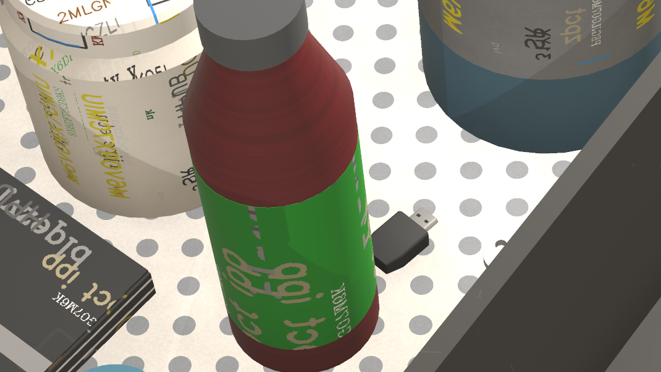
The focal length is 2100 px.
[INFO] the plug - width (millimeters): 15
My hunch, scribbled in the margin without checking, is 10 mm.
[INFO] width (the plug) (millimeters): 15
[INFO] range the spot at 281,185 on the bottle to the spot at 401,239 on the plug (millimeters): 109
